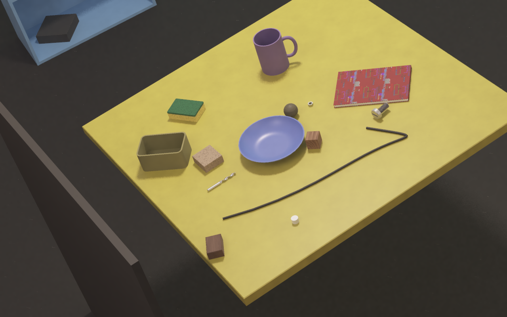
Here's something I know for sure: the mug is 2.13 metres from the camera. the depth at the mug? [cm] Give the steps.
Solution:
Distance: about 213.0 cm (your figure)
Answer: 213.0 cm
